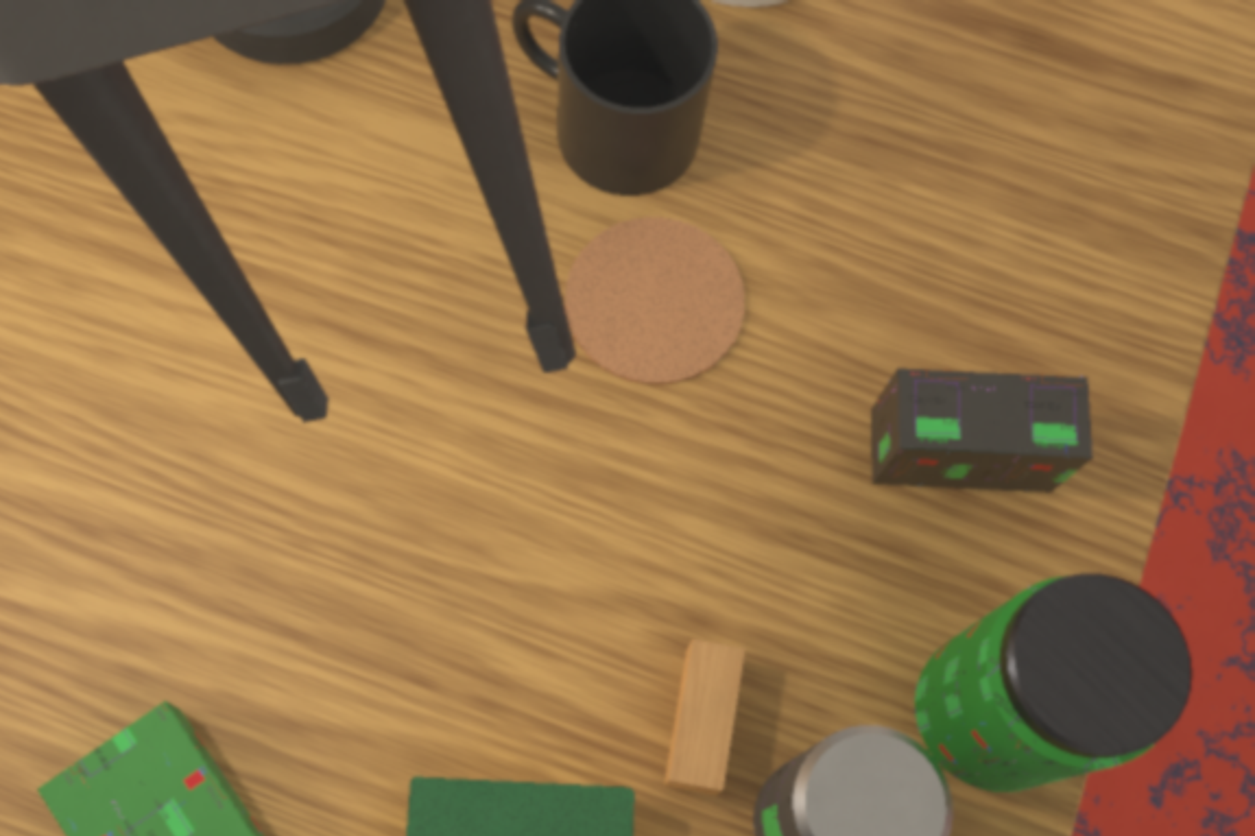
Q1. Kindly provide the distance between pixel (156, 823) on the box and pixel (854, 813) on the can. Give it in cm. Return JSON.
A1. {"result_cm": 32.3}

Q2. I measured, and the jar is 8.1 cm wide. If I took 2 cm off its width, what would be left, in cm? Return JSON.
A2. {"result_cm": 6.1}

